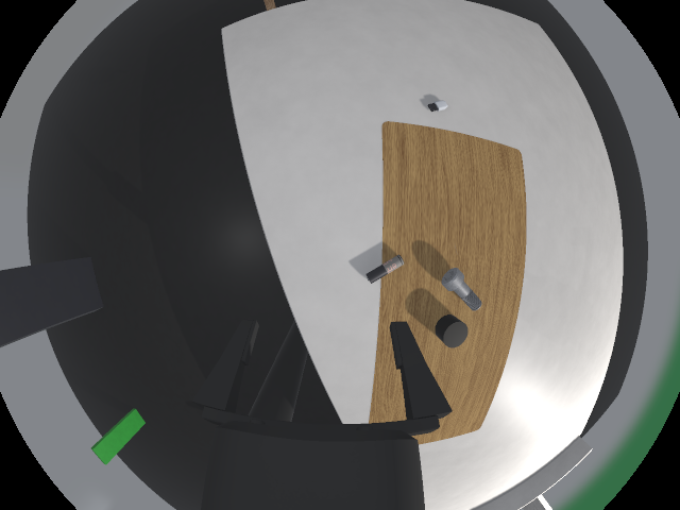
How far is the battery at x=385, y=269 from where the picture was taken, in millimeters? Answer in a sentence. The distance between the lens and the battery at x=385, y=269 is 280 mm.
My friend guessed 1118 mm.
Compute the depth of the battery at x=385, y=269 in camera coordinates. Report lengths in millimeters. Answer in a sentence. The battery at x=385, y=269 is at a depth of 280 mm.
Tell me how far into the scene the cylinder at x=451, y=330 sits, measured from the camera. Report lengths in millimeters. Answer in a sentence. The distance from the camera to the cylinder at x=451, y=330 is 271 mm.
